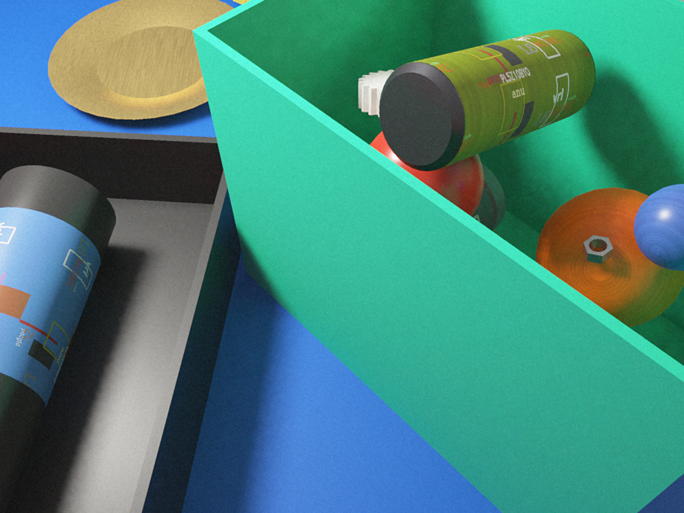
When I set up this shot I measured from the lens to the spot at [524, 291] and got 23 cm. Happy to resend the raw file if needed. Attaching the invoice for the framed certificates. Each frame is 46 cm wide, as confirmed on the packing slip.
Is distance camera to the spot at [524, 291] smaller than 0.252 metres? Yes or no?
yes

